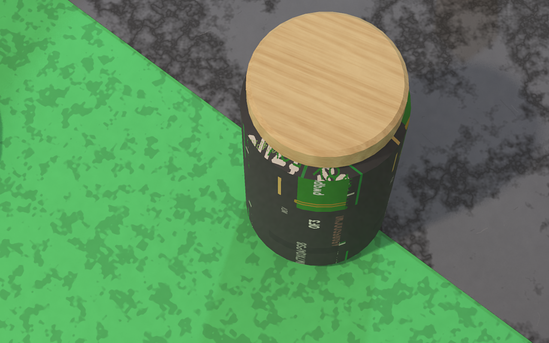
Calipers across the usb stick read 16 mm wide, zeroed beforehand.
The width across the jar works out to 69 mm.
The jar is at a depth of 449 mm.
